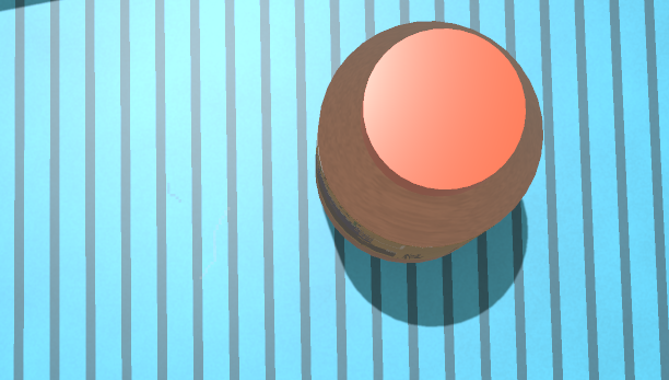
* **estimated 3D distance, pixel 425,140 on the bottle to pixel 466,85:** 13 mm.
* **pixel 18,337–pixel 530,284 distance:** 126 mm.
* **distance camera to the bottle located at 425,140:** 286 mm.
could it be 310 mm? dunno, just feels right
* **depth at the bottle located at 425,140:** 286 mm.
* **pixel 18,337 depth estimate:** 378 mm.
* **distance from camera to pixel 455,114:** 286 mm.
